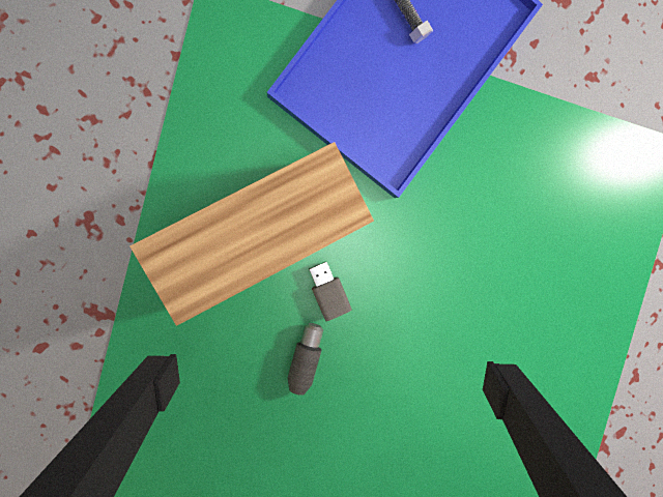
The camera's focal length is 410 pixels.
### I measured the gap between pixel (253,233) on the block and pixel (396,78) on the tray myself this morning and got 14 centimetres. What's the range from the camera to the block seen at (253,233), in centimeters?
19.6

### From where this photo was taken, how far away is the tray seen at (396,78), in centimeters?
25.8

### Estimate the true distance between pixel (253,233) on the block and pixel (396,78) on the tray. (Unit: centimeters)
14

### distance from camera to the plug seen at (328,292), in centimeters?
25.5

